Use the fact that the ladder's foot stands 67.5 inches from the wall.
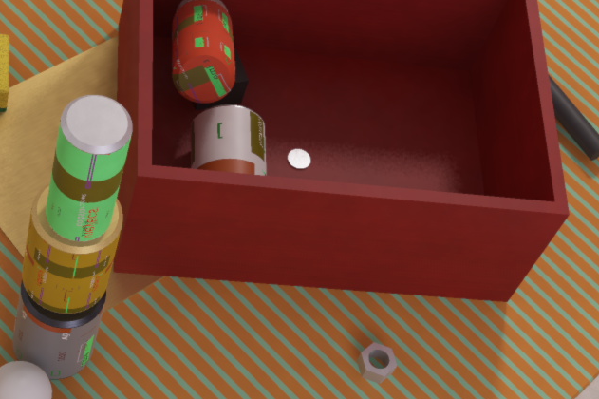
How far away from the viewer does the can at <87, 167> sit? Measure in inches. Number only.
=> 45.2
